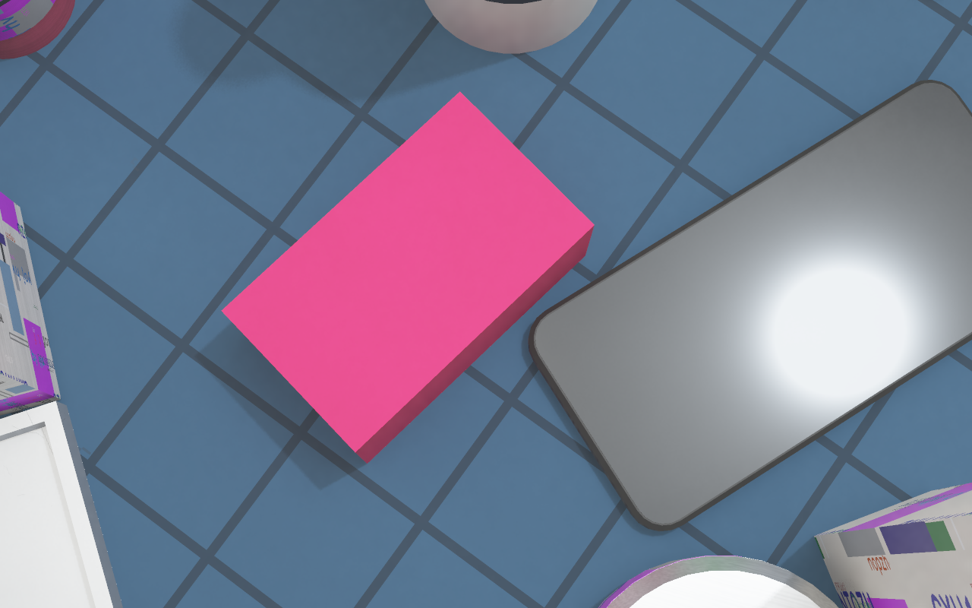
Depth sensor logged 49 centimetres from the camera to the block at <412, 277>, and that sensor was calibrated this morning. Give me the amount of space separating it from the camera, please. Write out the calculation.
Depth = 49.0 cm, as given
There's nothing to calculate: the depth is 49.0 cm.
